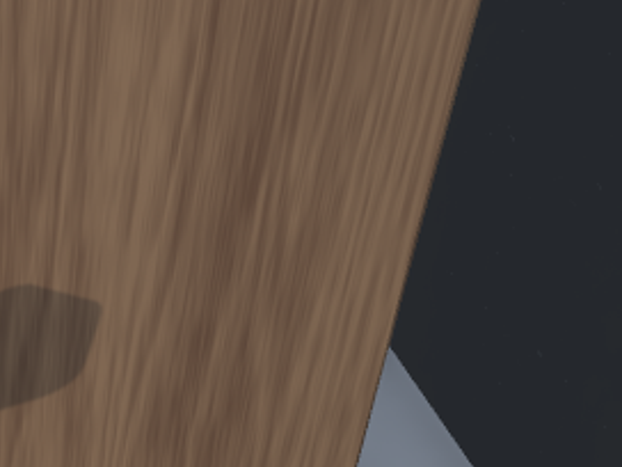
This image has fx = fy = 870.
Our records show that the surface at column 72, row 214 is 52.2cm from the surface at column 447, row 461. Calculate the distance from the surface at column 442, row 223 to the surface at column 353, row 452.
103.4cm

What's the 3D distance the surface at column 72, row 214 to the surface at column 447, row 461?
52.2cm

